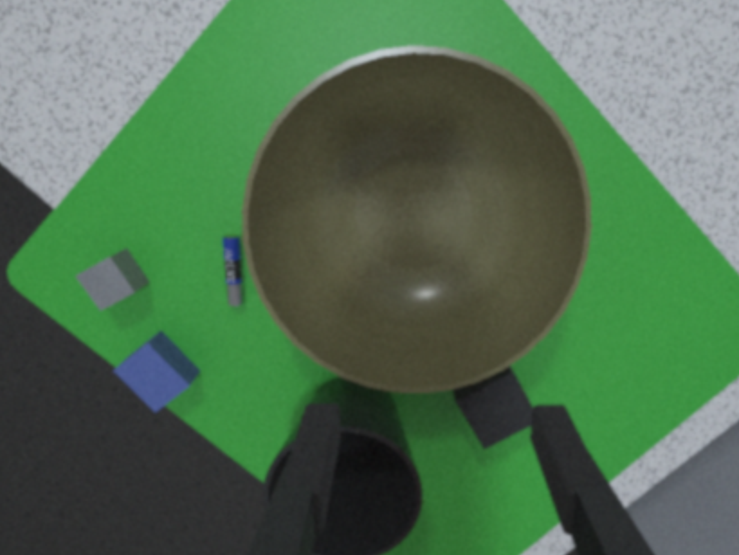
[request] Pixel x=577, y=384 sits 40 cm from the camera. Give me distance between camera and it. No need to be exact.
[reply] 40 cm
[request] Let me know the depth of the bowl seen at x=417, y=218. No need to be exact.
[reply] Approximately 37 cm
